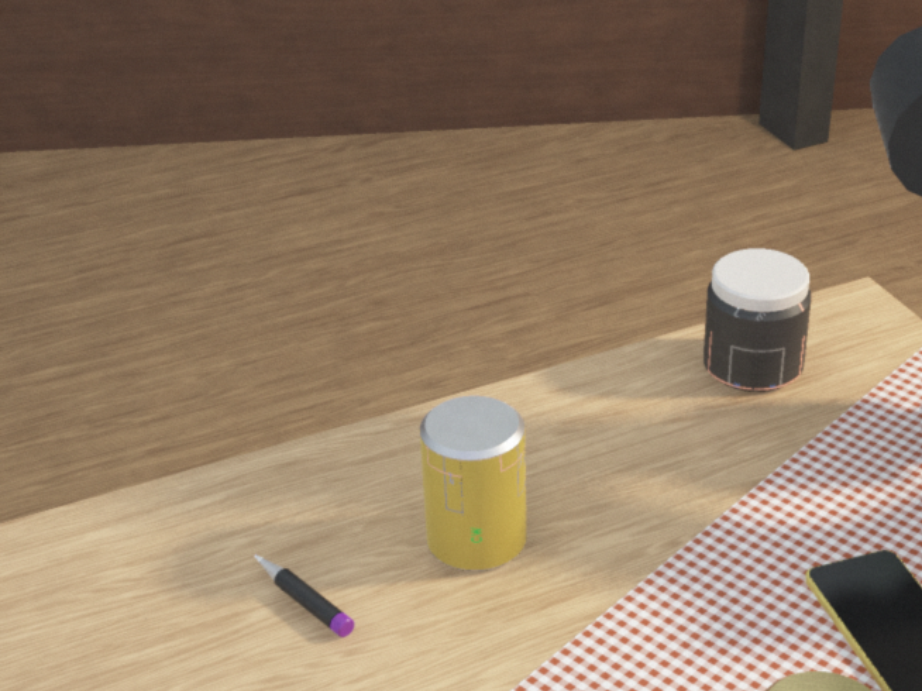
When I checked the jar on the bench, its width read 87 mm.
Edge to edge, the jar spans 87 mm.
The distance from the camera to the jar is 1358 mm.
